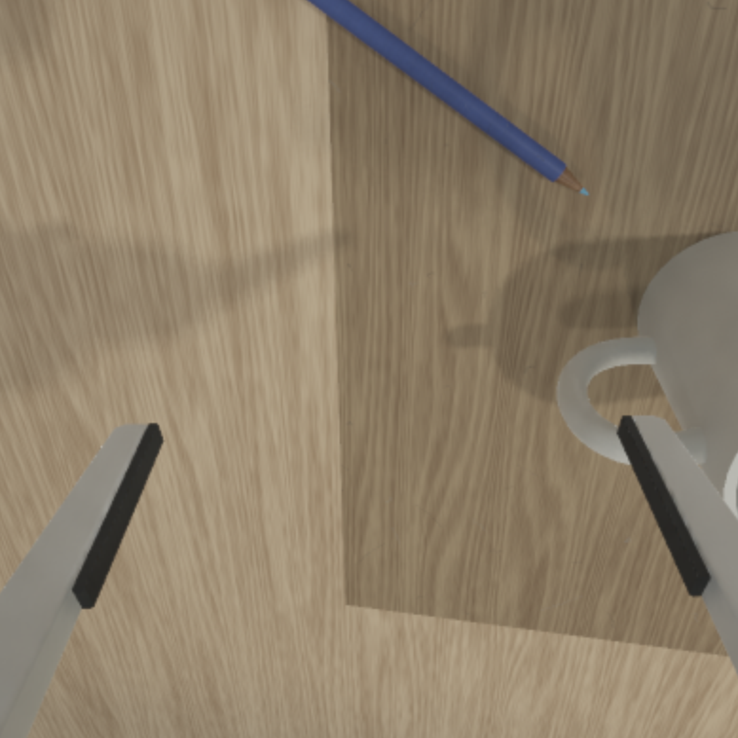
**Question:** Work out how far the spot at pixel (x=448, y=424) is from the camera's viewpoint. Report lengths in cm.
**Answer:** about 26.9 cm

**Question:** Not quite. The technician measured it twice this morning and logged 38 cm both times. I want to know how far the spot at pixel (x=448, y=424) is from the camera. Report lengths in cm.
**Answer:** 38 cm

